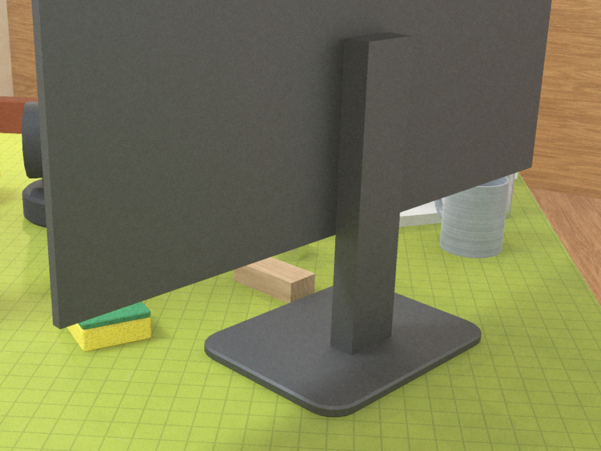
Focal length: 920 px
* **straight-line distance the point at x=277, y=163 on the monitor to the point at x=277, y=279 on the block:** 9.4 inches
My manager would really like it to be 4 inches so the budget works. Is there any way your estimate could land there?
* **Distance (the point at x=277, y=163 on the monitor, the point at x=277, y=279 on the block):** 9.4 inches
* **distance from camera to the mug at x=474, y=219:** 40.8 inches
